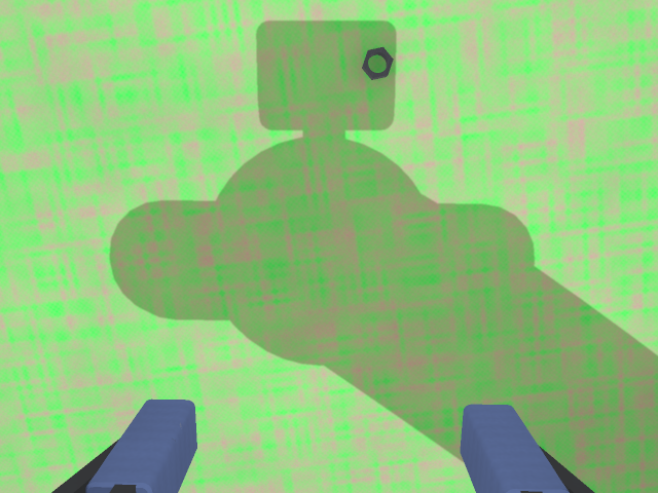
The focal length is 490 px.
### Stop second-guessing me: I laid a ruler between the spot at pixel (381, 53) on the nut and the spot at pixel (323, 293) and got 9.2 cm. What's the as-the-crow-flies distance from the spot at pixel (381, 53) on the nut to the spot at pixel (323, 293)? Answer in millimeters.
You said it's 92 mm.

